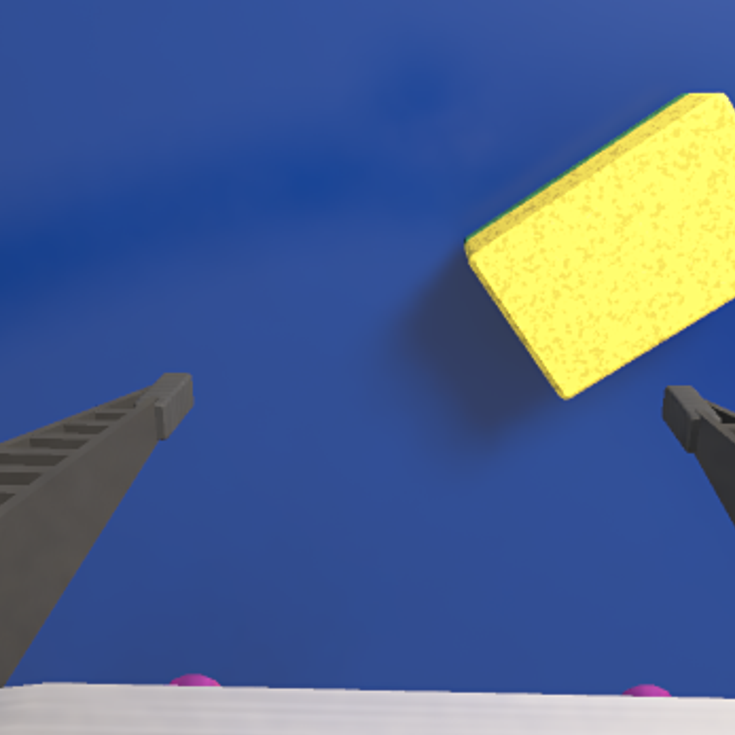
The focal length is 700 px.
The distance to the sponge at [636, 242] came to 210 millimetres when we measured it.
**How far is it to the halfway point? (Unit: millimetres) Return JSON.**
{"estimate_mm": 105}

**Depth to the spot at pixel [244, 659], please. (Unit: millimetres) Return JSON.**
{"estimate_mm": 322}

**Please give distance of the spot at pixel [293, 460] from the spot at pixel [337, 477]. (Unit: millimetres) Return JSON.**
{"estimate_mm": 19}

